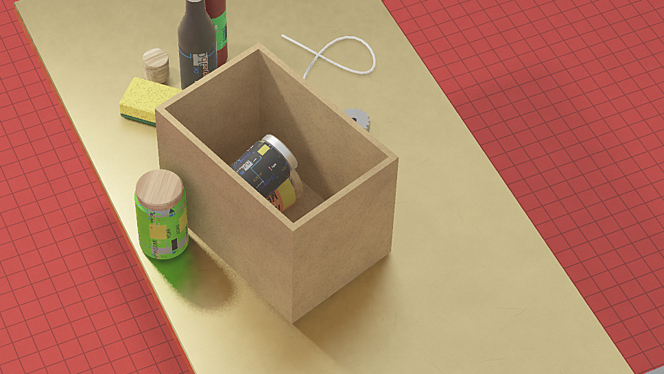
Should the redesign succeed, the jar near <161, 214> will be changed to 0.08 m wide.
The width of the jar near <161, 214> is 0.07 m.
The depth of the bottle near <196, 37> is 2.69 m.
